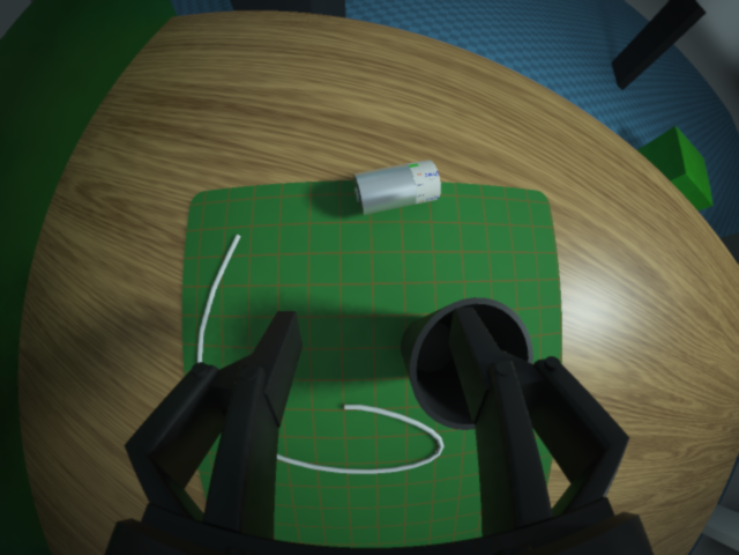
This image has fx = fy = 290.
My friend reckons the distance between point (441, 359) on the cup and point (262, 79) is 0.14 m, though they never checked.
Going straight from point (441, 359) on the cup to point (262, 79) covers 0.32 m.
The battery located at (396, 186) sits 0.2 m from the camera.
